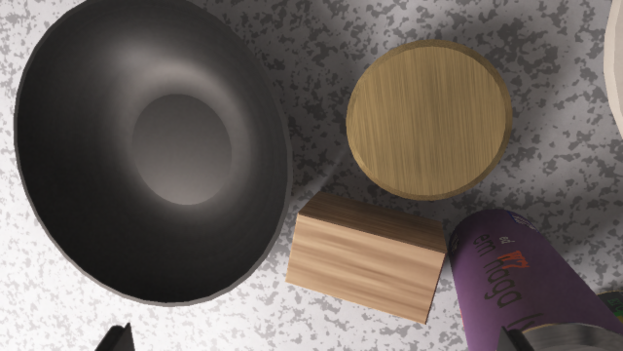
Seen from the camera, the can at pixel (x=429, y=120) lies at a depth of 20.8 cm.
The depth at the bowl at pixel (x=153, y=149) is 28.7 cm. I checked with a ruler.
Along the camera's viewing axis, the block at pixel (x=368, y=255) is 21.2 cm out.
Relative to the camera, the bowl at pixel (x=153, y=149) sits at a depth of 28.7 cm.
